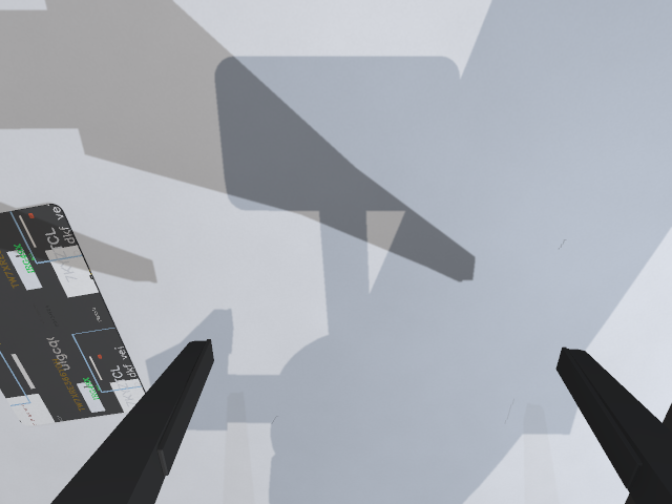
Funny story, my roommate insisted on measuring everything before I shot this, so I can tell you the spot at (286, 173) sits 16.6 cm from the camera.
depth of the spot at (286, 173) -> That's given as 16.6 cm.
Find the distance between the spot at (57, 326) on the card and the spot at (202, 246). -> Straight line: 7.4 cm.
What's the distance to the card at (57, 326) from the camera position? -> Depth: 19.2 cm.
